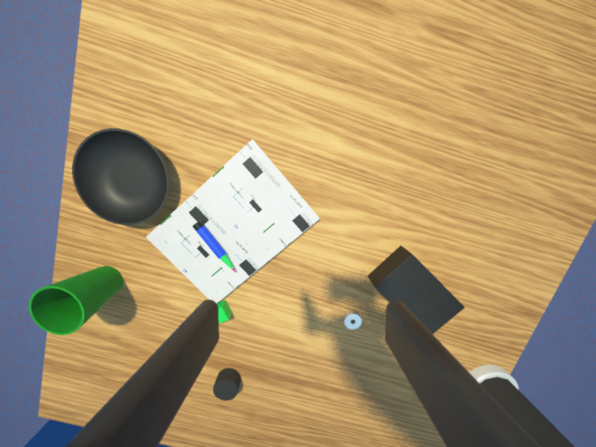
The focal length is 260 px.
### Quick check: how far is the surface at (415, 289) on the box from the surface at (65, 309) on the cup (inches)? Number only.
19.6

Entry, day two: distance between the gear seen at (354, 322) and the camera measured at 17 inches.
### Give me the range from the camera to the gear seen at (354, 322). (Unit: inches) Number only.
17

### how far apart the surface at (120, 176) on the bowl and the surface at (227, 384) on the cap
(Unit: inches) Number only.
14.4

